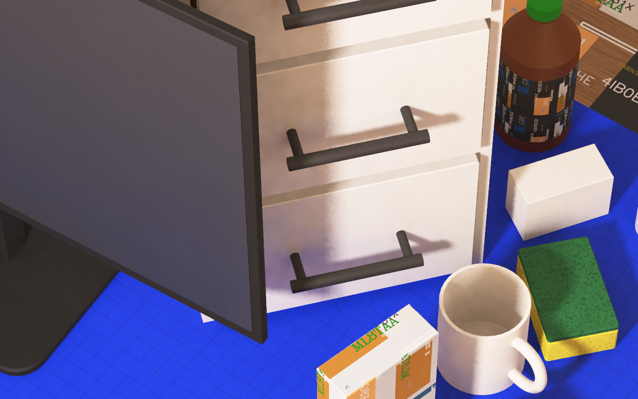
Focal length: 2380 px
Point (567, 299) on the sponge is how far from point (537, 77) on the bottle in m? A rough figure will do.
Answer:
0.2
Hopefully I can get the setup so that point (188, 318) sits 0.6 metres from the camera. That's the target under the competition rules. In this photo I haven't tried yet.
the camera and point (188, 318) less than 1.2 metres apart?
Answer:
No.
